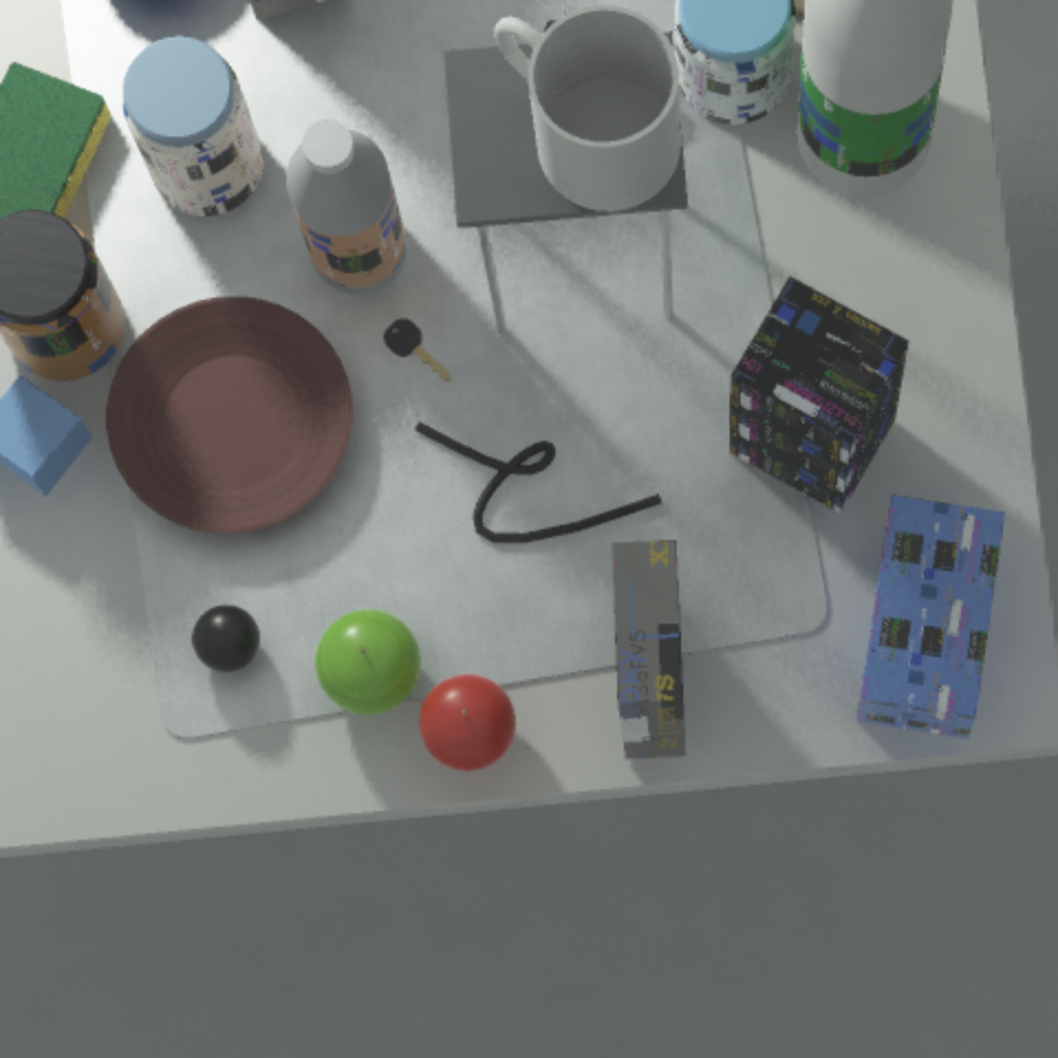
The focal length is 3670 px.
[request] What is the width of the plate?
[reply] 0.16 metres
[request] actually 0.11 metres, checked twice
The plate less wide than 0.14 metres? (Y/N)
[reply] Y
